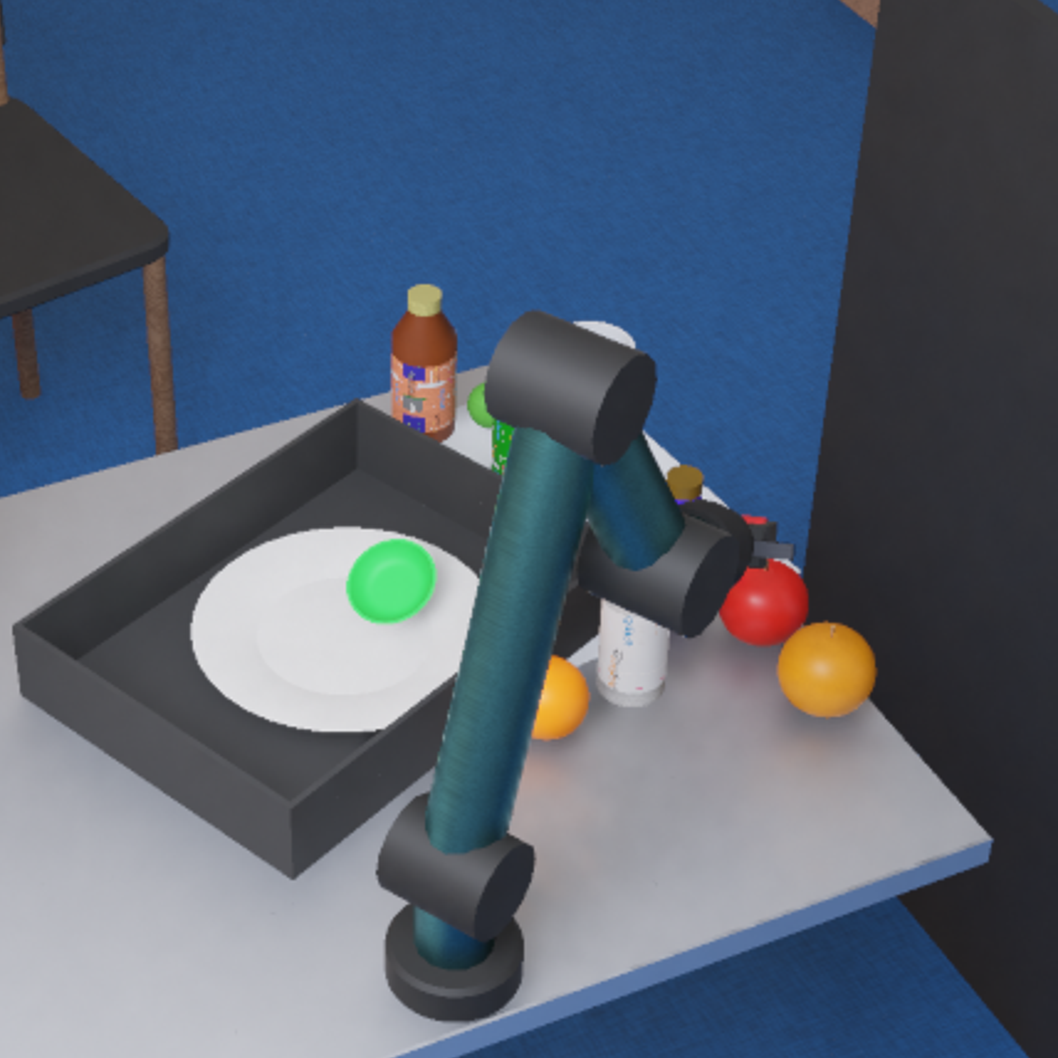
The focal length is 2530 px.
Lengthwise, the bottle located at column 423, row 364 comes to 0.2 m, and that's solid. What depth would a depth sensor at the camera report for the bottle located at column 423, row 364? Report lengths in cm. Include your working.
Physical span: about 20.0 cm, as given
Edge pixels: (423, 285), (423, 431)
Span in the image = 431 - 285 = 146 px
Distance = focal length * physical span / span in the image = 2530 * 20.0 / 146 = 346.6 cm
